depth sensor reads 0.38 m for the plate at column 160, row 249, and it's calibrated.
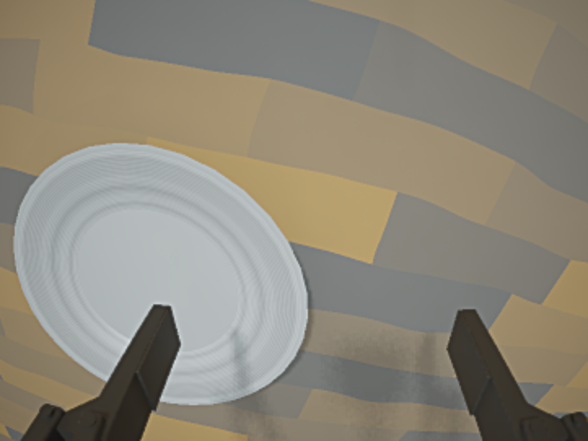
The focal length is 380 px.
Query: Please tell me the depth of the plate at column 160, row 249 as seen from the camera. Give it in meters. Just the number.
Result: 0.38
